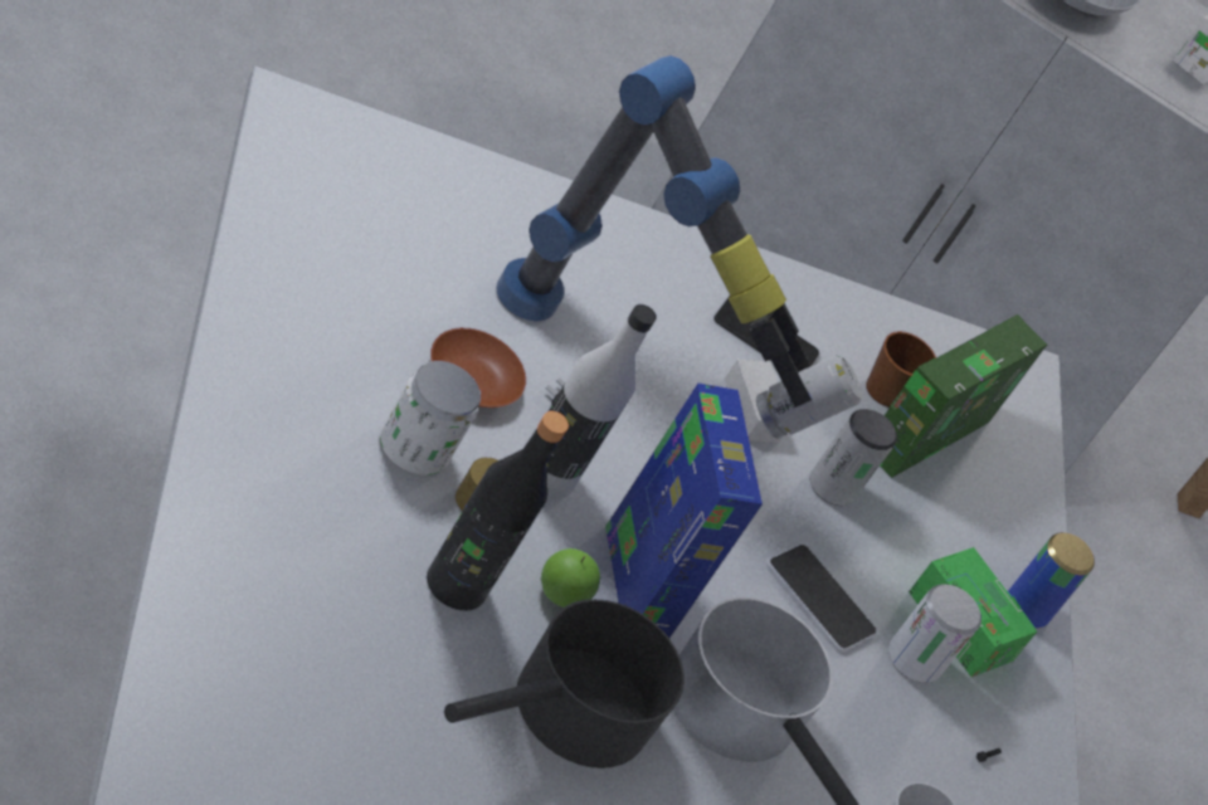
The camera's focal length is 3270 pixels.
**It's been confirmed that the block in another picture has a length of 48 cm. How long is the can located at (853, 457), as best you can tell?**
13 cm

